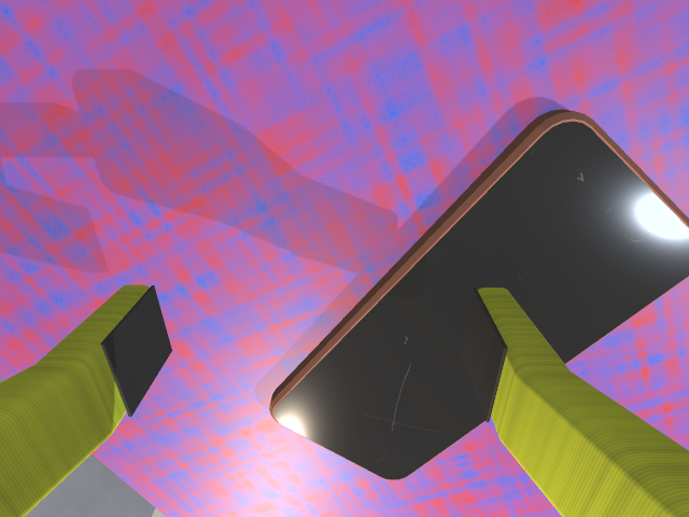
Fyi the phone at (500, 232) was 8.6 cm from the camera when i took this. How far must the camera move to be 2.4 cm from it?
That comes to 6.2 cm.
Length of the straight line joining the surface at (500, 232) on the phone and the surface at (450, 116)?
It comes to 2.8 cm.
